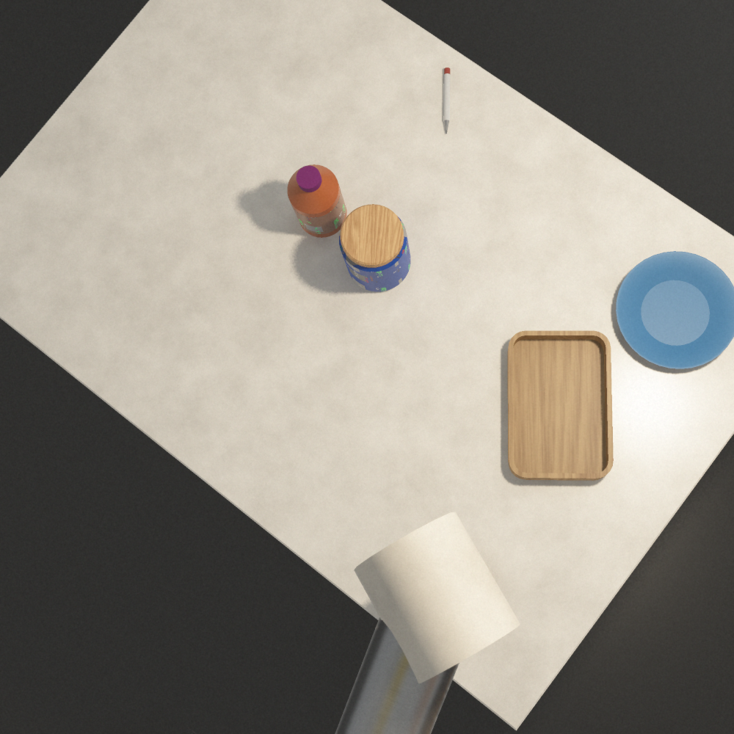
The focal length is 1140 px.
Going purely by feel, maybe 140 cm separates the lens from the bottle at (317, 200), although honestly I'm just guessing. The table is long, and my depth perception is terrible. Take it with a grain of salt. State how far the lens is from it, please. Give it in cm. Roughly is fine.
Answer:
142 cm
